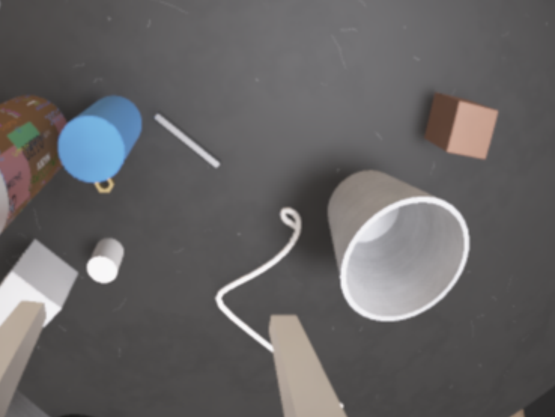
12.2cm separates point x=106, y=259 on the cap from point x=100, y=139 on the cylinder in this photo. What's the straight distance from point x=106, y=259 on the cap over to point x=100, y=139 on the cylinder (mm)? You said it's 122 mm.
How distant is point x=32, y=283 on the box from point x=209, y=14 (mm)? 256 mm
